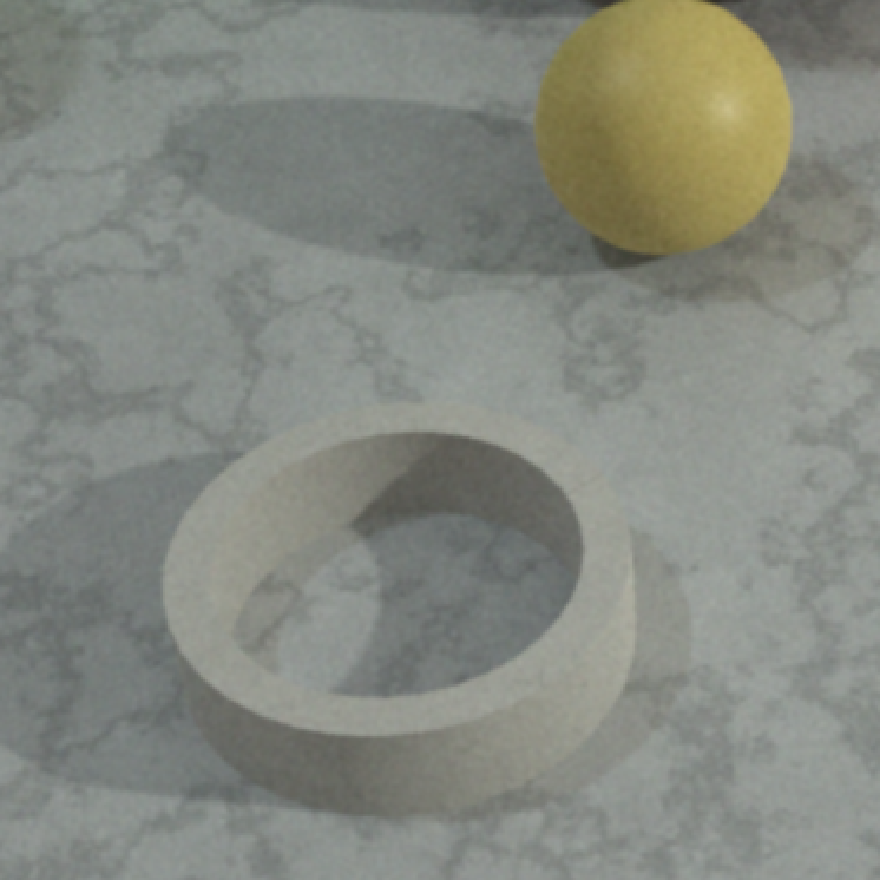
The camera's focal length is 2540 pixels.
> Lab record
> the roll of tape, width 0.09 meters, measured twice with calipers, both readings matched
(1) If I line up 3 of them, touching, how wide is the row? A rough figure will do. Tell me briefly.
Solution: It works out to 0.27 meters.
